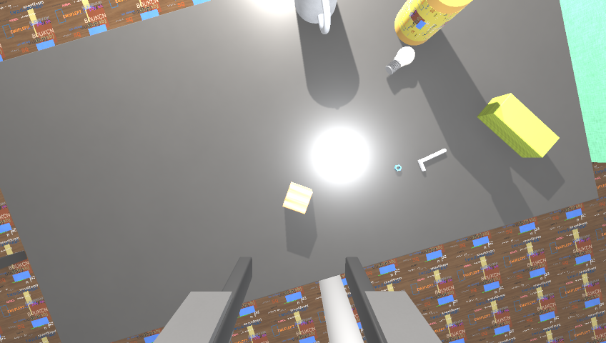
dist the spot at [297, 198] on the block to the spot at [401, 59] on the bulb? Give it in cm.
About 27.2 centimeters.

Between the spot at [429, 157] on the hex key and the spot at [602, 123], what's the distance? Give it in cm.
About 54.7 centimeters.

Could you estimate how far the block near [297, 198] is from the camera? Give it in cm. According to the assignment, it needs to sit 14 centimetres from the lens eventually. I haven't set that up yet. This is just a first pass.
About 37.2 centimeters.

